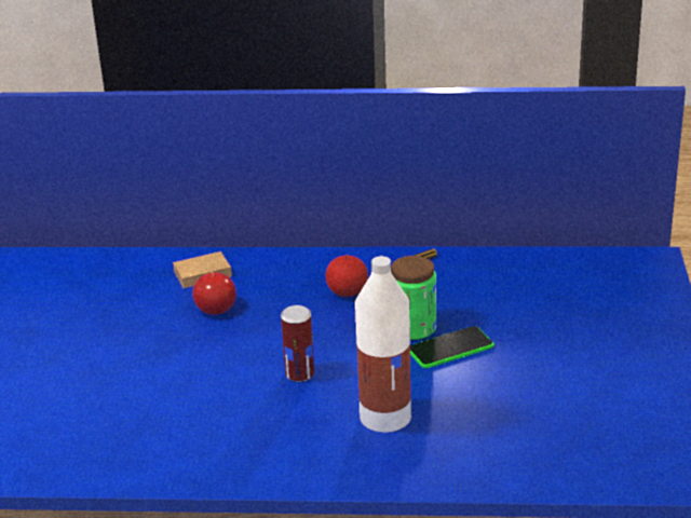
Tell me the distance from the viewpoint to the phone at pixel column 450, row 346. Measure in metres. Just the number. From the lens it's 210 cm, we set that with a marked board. 2.1
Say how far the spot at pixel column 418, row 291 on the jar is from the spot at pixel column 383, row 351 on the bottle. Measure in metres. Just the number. 0.24
